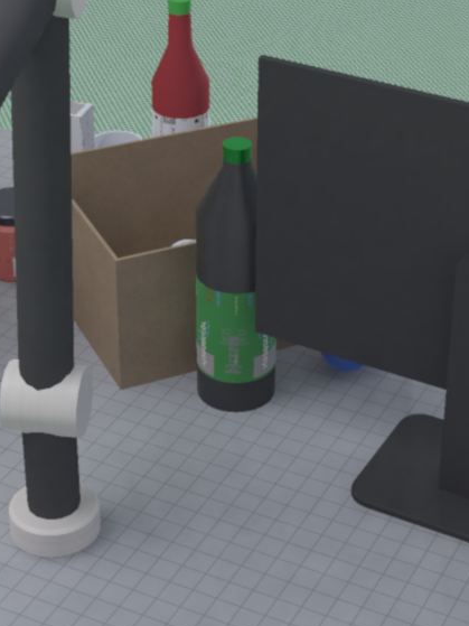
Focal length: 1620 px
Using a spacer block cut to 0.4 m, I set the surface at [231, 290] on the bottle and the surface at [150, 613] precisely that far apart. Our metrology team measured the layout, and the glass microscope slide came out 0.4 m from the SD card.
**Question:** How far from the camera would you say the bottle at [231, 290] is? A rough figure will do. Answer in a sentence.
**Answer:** Along the camera's viewing axis, the bottle at [231, 290] is 1.9 m out.

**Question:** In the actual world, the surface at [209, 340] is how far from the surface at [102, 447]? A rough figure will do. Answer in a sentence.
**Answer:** From the surface at [209, 340] to the surface at [102, 447] it is 0.2 m.

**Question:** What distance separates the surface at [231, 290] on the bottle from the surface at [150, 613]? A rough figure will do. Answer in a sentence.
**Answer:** The segment joining the surface at [231, 290] on the bottle and the surface at [150, 613] has a length of 0.4 m.

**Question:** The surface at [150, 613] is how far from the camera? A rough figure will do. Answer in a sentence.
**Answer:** The distance from the camera to the surface at [150, 613] is 1.7 m.

